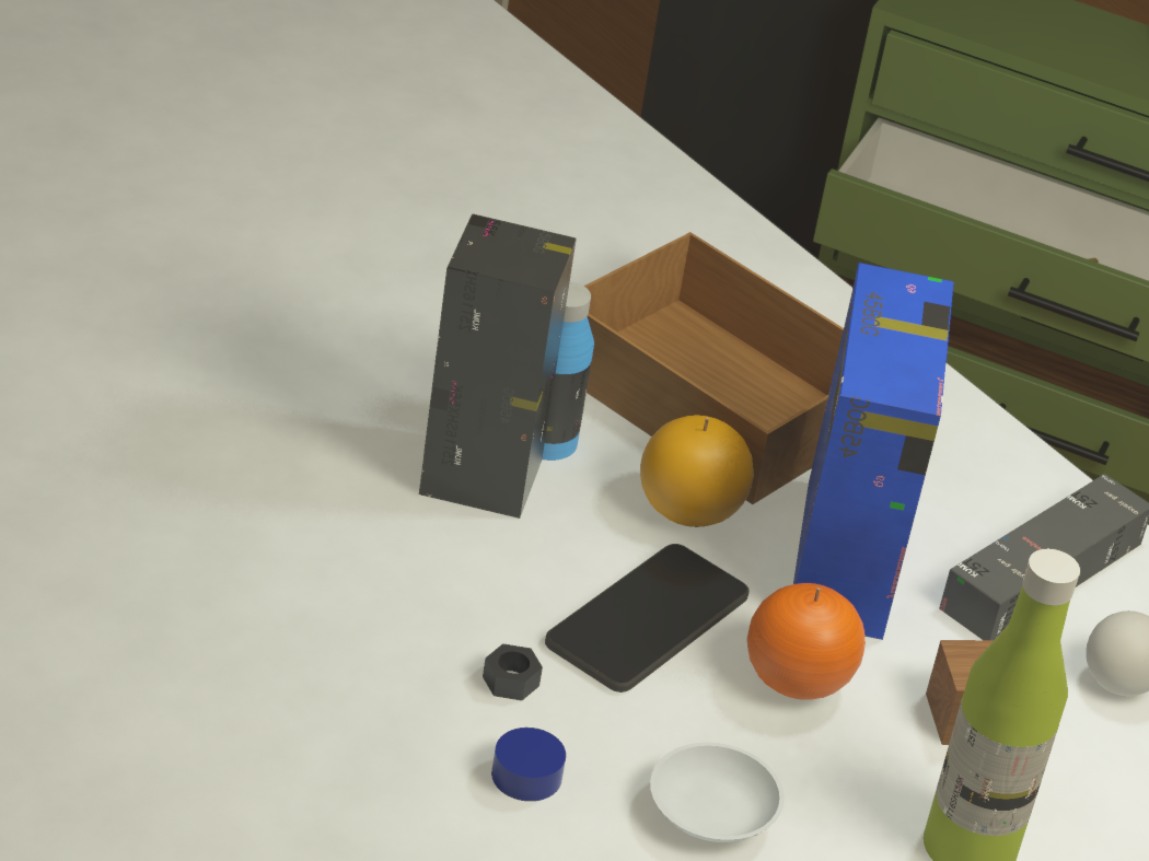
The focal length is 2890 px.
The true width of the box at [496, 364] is 0.08 m.
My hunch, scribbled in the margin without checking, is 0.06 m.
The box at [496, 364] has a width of 0.08 m.
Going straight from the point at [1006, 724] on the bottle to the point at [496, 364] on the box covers 0.44 m.
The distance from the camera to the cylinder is 1.76 m.
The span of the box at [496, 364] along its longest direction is 0.2 m.
